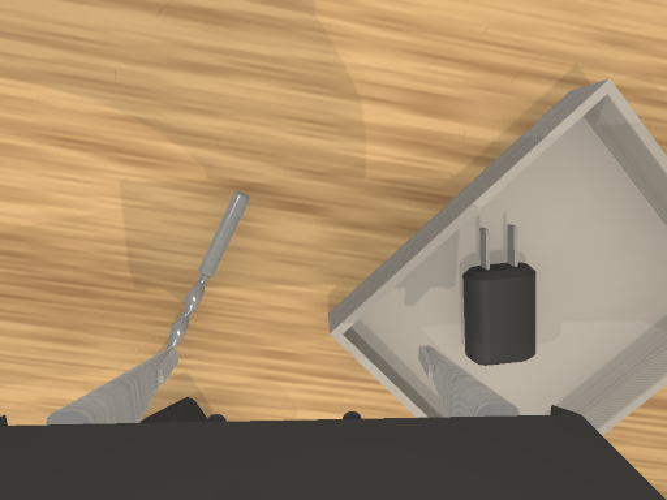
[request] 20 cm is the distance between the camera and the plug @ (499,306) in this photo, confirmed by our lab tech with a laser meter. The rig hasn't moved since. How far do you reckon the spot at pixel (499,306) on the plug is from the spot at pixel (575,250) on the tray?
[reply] approx. 5.9 cm
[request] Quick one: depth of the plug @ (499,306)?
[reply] 20 cm
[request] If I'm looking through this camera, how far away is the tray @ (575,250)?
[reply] approx. 21.6 cm
